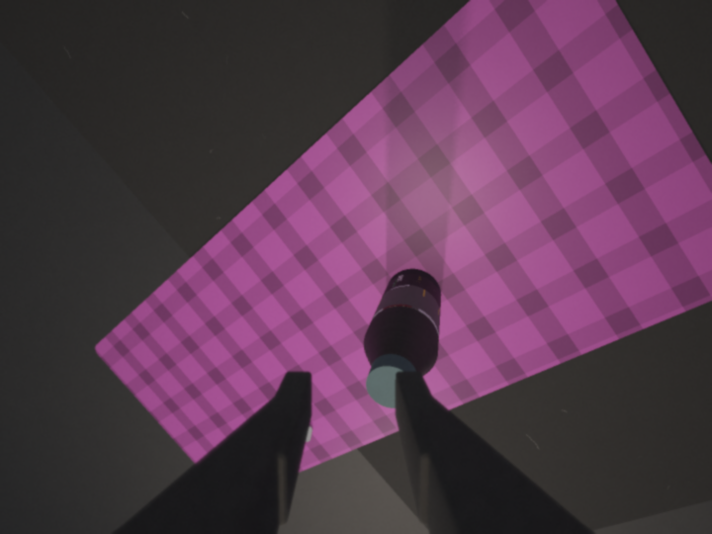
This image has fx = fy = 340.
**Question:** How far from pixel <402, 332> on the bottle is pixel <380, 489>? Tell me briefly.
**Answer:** 144.6cm or so.

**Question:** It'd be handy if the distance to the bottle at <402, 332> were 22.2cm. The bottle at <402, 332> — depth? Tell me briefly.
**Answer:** I'd say 22.7cm.

